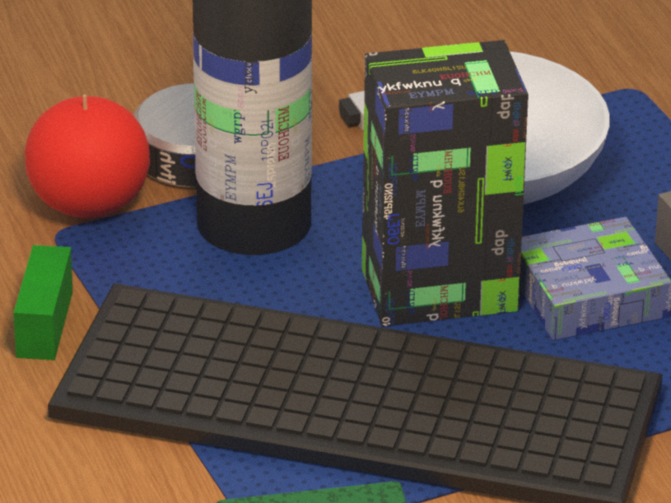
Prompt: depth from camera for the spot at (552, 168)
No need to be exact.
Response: About 2.3 m from the camera.

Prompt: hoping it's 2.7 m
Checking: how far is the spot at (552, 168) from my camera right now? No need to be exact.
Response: Somewhere near 2.3 m.

